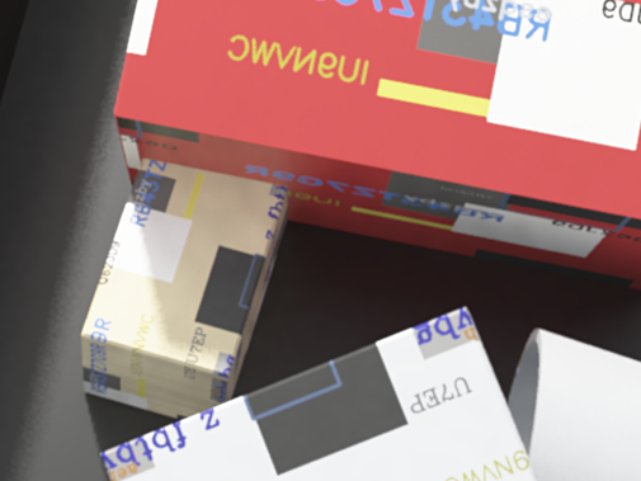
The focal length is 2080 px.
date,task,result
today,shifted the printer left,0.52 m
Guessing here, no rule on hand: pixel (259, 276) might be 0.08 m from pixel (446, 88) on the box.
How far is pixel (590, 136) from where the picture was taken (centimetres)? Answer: 52.7 cm.
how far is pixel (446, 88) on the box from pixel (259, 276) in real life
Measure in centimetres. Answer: 7.2 cm.
